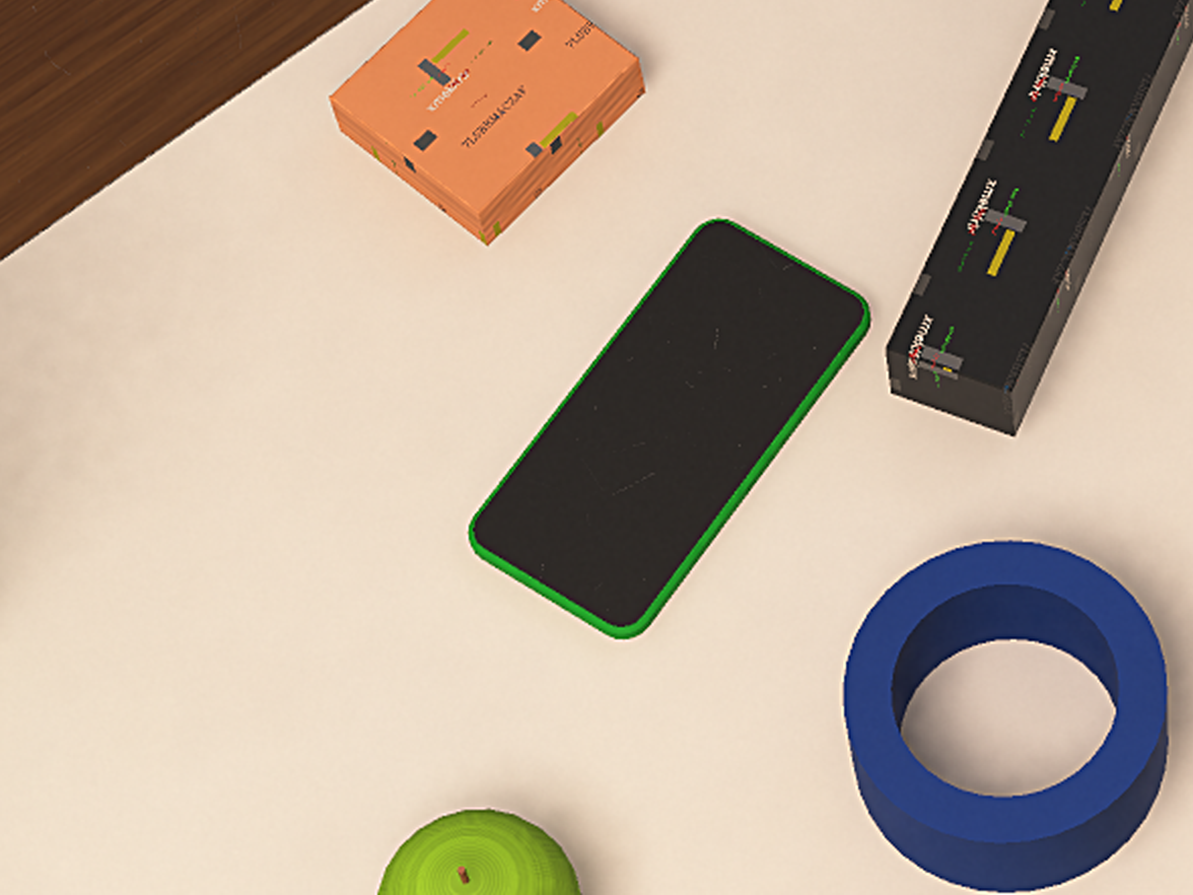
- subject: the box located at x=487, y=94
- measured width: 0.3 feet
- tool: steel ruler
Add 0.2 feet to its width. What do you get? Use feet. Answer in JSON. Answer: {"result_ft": 0.5}
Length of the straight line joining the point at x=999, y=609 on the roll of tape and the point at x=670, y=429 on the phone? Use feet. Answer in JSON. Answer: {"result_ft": 0.5}
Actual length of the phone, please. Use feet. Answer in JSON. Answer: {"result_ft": 0.5}
